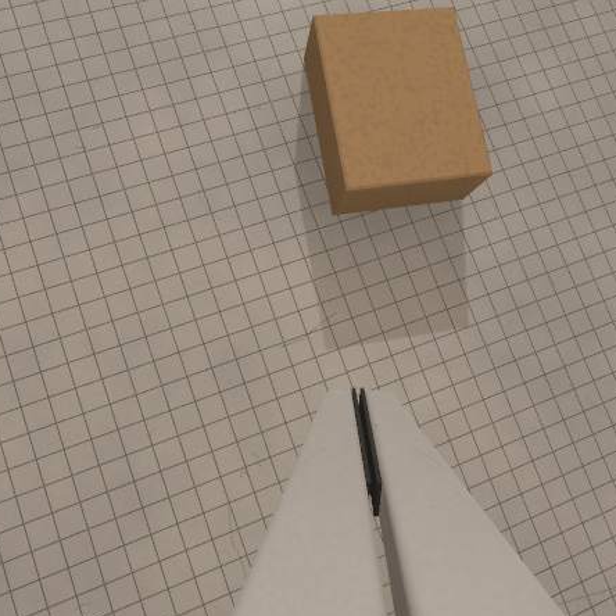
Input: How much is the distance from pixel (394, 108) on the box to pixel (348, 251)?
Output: The segment joining pixel (394, 108) on the box and pixel (348, 251) has a length of 5.1 centimeters.
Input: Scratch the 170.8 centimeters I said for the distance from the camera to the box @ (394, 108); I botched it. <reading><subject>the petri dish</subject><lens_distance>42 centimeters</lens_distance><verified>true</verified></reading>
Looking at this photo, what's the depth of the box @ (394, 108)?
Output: The depth of the box @ (394, 108) is 18.2 centimeters.
